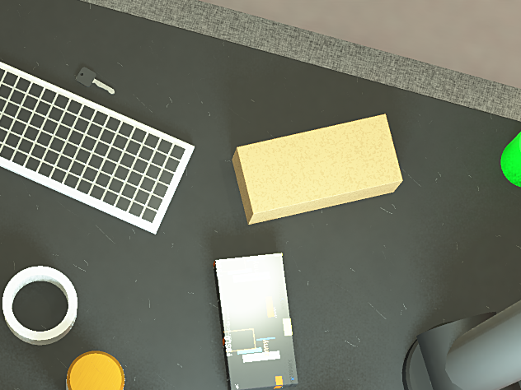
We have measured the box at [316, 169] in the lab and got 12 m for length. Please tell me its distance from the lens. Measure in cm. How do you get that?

12 m can't be right, so I'll go by the picture.
Real size ≈ 20.9 cm
Edges: (239, 186), (395, 151)
Size in pixels = √((395 - 239)² + (186 - 151)²) = 160 px
Focal length ≈ 1870 px
Distance = focal length × real size / size in pixels = 1870 × 20.9 / 160 = 244.3 cm
